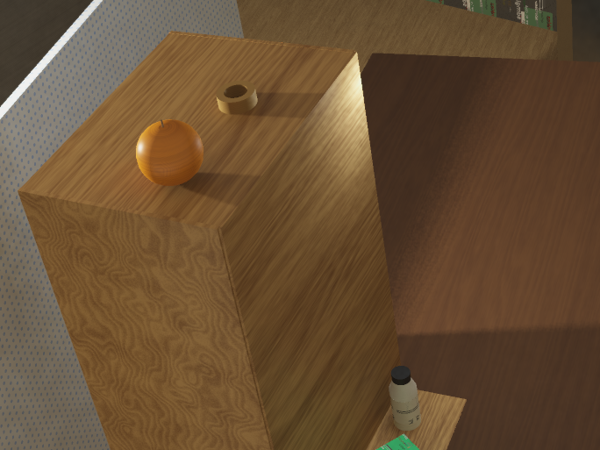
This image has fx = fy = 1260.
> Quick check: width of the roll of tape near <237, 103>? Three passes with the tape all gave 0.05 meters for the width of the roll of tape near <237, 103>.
0.05 meters.
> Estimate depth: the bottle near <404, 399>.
1.95 meters.
